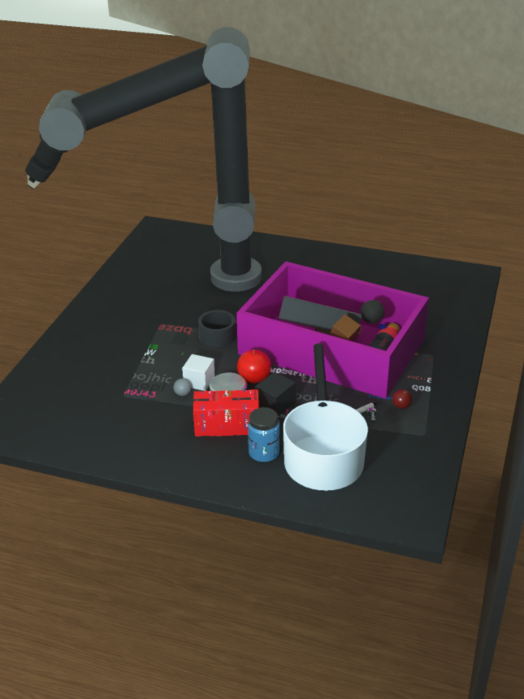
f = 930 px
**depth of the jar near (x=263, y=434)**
Approximately 1.89 meters

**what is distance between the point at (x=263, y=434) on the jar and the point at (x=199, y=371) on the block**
Approximately 0.29 meters

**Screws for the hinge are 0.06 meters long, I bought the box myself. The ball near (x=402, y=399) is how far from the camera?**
Approximately 2.05 meters

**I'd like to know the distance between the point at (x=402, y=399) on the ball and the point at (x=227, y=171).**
Approximately 0.72 meters

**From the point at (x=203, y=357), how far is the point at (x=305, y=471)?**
Approximately 0.43 meters

